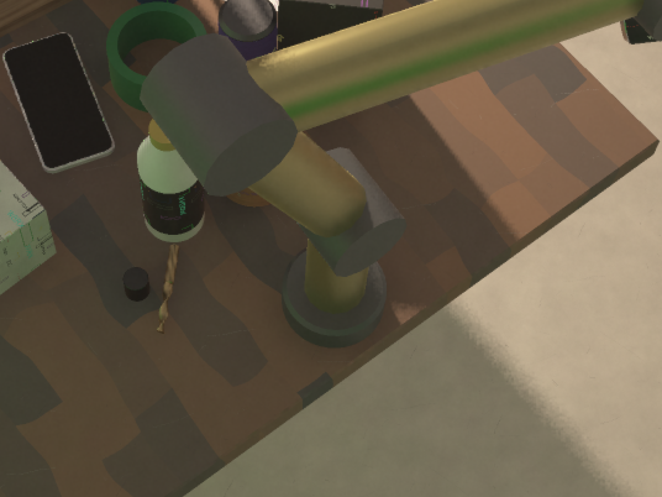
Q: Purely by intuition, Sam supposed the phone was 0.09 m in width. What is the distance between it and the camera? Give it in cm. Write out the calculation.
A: Real size ≈ 6.9 cm
Edge pixels: (23, 115), (91, 90)
Apparent size = √((91 - 23)² + (115 - 90)²) = 72 px
Focal length ≈ 1520 px
Depth = focal length · real size / apparent size = 1520 · 6.9 / 72 = 145.7 cm
